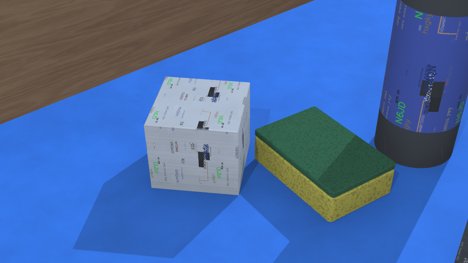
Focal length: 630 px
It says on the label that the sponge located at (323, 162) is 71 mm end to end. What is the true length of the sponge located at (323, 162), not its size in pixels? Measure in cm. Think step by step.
Actual size ≈ 7.1 cm (given)
No estimate is needed, so the answer is 7.1 cm.
